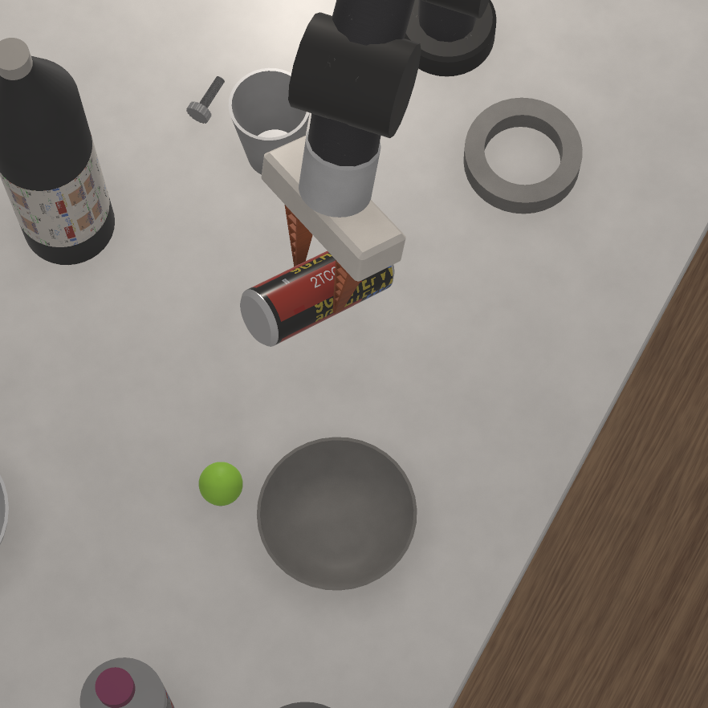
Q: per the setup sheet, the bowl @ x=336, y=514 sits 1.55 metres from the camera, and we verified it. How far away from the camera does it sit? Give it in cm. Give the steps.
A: Distance from the camera ≈ 155.0 cm (from the question)
No estimate is needed, so the answer is 155.0 cm.
